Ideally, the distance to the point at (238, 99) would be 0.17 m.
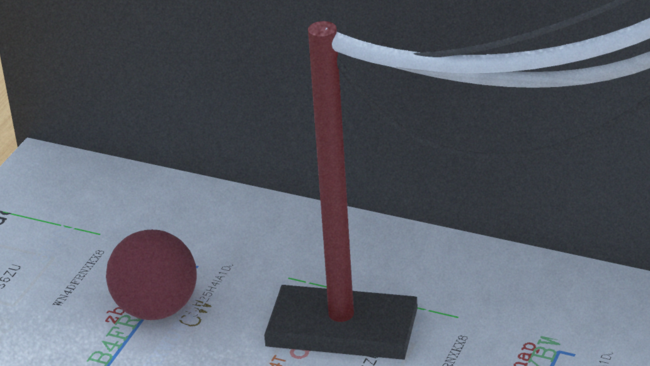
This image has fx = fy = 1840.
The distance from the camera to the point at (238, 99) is 1.442 m.
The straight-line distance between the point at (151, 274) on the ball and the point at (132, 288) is 0.017 m.
